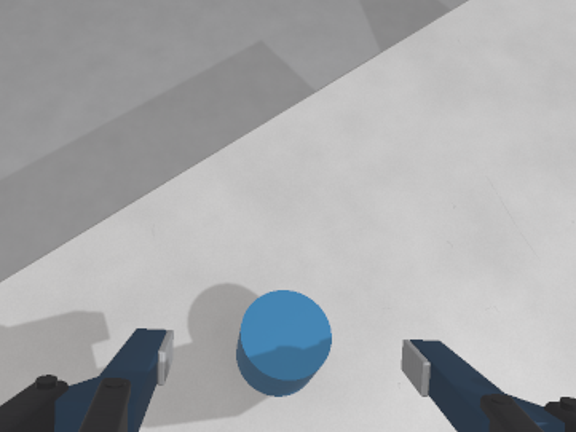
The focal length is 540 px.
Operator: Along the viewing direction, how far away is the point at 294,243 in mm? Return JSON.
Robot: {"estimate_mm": 231}
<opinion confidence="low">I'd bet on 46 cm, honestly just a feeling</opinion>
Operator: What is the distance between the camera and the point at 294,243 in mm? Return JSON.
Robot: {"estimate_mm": 231}
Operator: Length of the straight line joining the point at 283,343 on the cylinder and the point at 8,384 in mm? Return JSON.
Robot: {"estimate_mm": 101}
